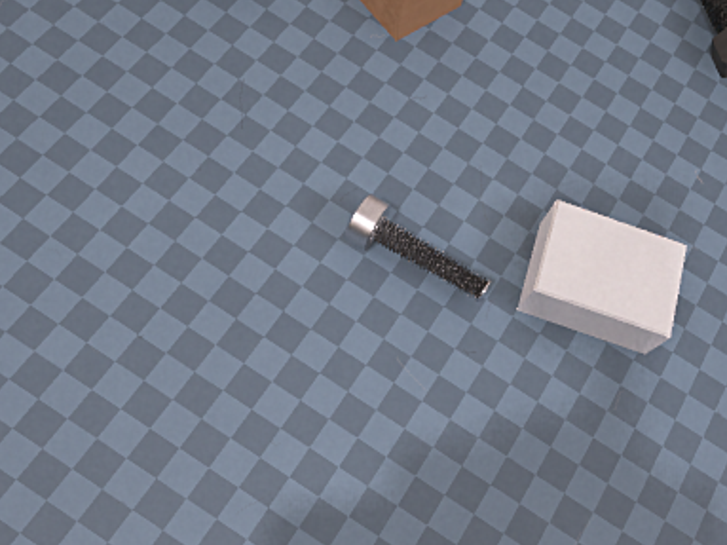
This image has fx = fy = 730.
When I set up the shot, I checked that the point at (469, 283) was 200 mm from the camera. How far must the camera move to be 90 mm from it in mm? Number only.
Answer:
110
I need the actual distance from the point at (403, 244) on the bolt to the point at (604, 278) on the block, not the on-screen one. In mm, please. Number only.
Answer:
56
